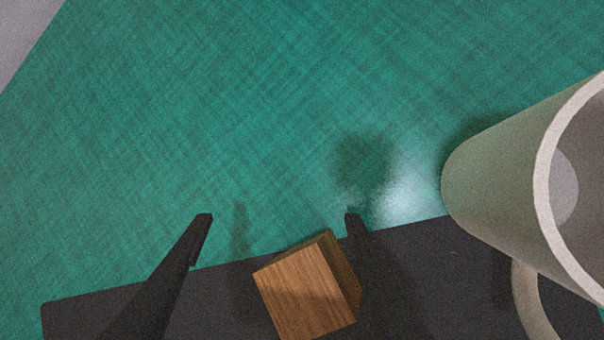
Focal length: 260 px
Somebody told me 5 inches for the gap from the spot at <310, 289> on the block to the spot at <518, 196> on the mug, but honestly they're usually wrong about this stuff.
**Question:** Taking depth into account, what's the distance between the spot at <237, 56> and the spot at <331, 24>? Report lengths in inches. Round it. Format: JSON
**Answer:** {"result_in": 3}

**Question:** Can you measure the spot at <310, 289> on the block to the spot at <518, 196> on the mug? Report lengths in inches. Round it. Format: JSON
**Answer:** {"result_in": 4}

